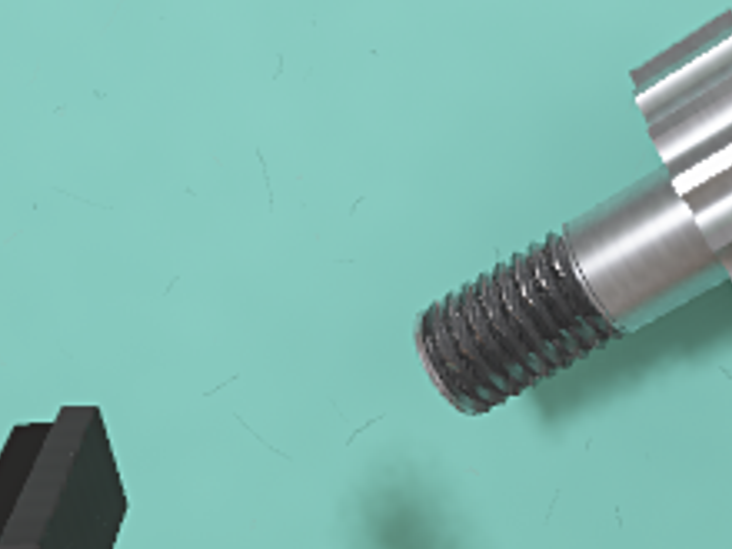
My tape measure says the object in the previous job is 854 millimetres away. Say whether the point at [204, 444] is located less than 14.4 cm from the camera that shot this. nope
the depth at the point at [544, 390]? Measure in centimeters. Maybe 19.1 cm.
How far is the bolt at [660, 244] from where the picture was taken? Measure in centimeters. Looks like 14.6 cm.
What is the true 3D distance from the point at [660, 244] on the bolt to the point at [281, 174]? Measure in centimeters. roughly 8.9 cm
